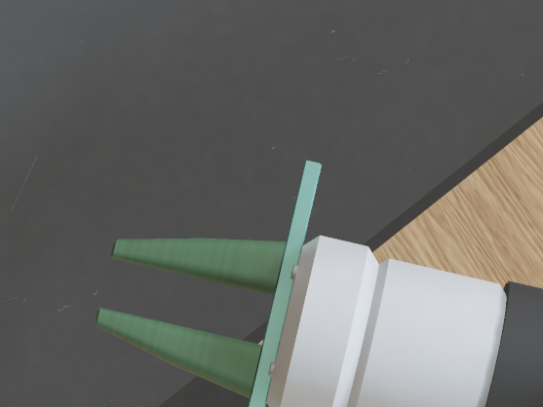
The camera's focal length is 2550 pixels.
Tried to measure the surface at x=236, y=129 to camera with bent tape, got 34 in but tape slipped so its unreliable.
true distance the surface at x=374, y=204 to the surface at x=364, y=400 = 12 in
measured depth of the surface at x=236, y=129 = 41 in
